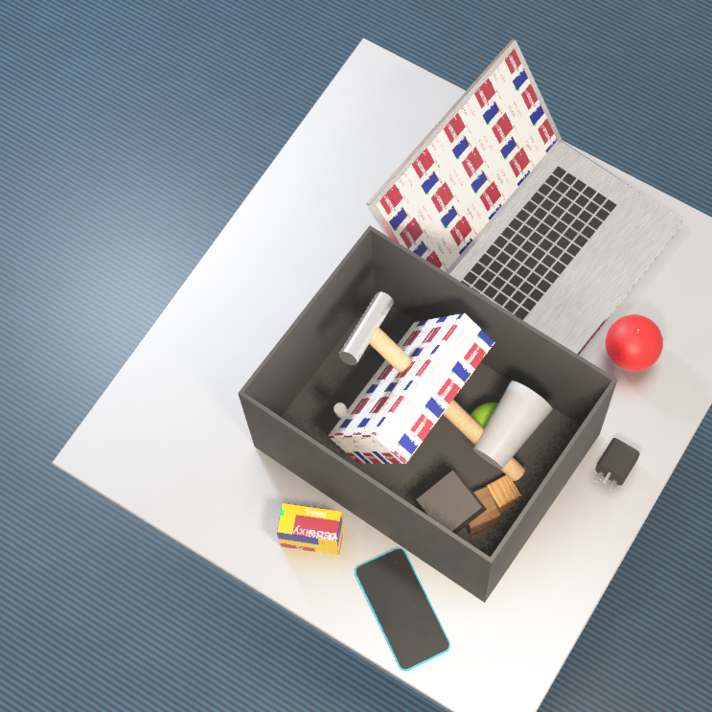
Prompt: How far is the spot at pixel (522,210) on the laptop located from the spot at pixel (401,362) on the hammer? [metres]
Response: 0.41

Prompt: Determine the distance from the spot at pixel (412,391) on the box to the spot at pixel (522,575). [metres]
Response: 0.34

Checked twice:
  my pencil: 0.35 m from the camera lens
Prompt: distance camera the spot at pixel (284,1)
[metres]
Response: 3.41

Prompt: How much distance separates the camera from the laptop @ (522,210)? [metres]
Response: 2.34

